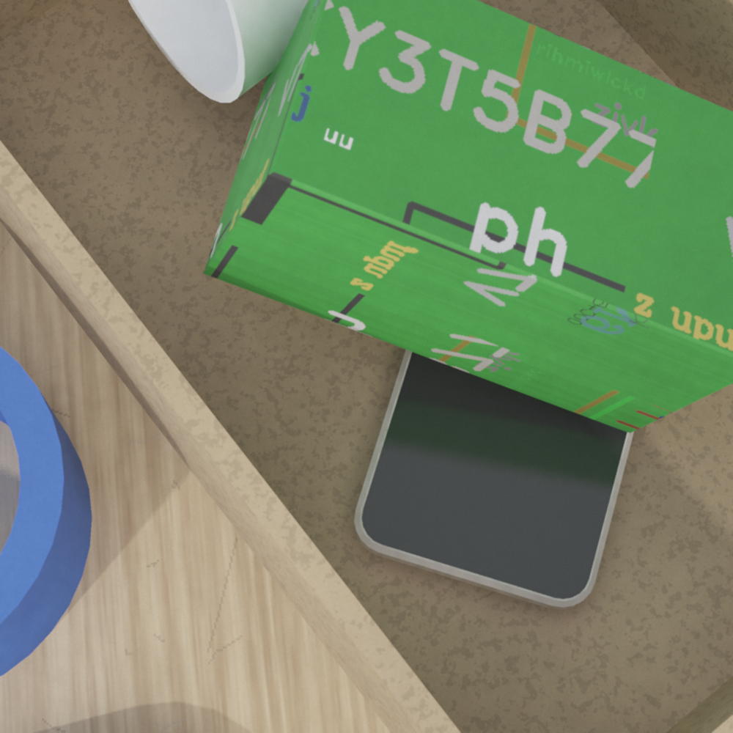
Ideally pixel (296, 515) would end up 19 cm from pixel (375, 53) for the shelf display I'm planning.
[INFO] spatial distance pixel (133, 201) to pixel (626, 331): 17 cm
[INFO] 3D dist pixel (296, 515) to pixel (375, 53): 14 cm
